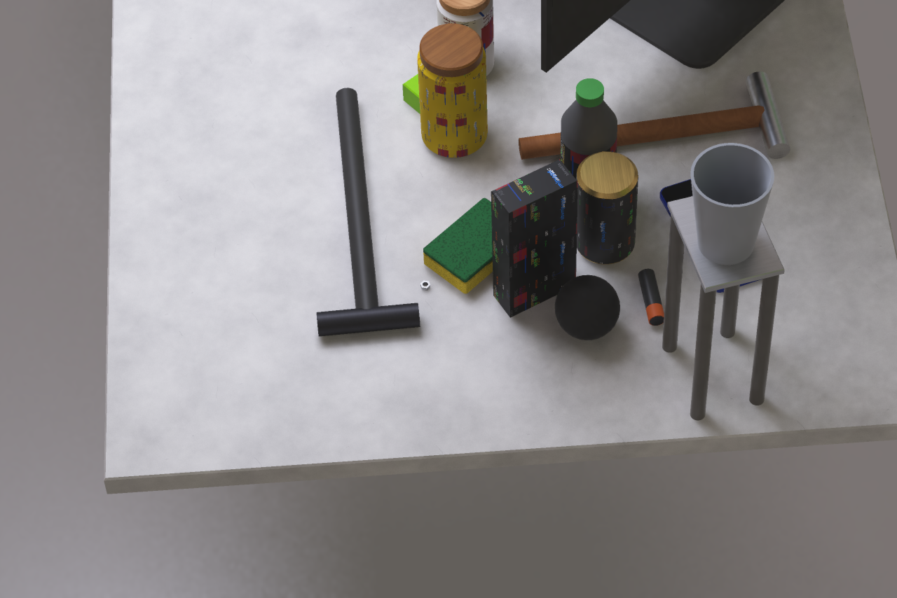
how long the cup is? about 0.4 feet
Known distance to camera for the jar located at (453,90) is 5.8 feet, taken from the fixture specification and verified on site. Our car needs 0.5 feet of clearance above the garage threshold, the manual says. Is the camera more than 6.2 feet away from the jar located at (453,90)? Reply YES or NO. NO
